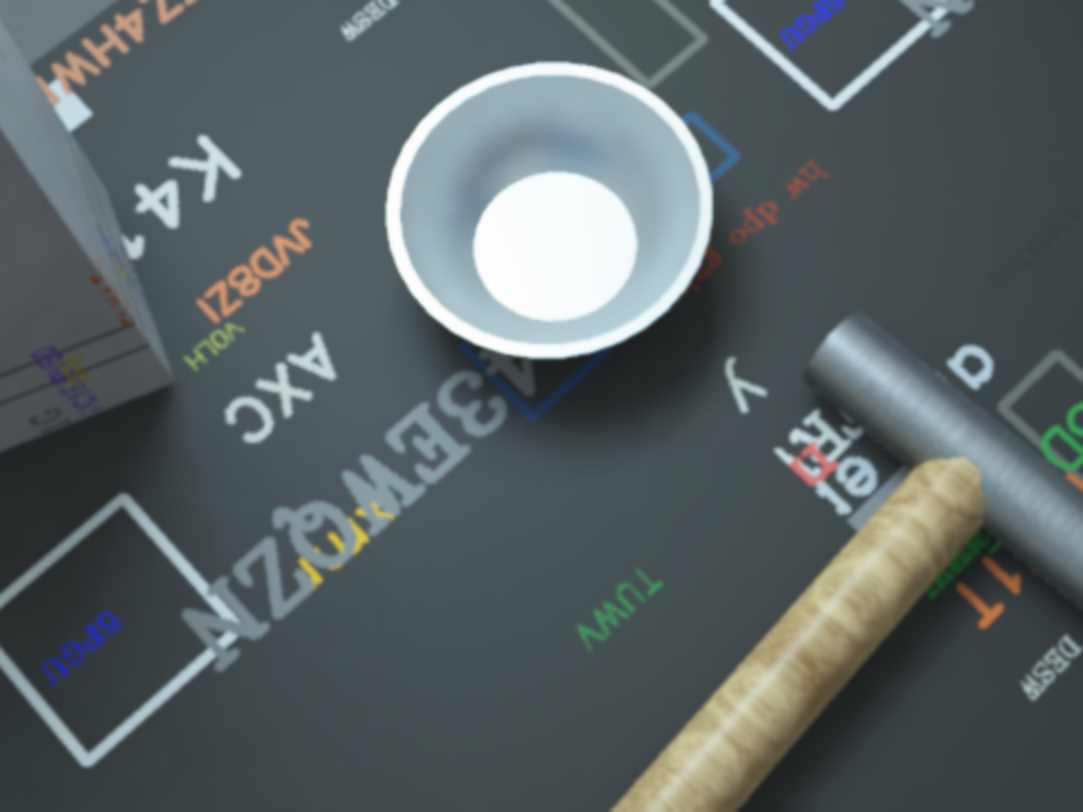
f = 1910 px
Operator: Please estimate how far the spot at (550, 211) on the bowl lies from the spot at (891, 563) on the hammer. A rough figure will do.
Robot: 6 inches
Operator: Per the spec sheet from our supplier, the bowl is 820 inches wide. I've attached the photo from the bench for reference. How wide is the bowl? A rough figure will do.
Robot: That 820 inches doesn't fit this picture. I'd estimate 4 inches.
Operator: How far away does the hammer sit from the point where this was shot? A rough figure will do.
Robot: 21 inches
